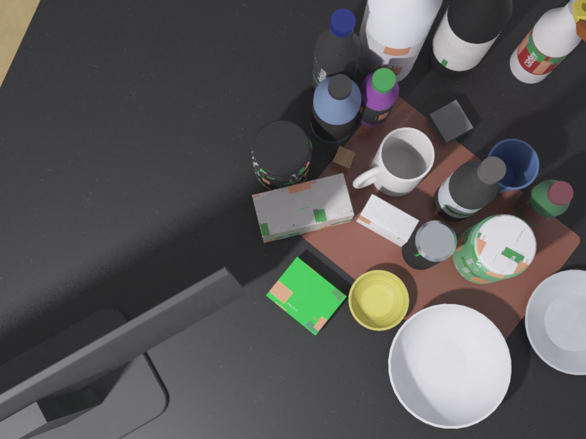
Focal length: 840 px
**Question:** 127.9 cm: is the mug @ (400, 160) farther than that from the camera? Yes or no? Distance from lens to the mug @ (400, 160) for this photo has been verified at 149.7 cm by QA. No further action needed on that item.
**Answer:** yes

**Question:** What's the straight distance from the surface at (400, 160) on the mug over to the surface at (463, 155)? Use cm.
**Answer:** It comes to 11.4 cm.

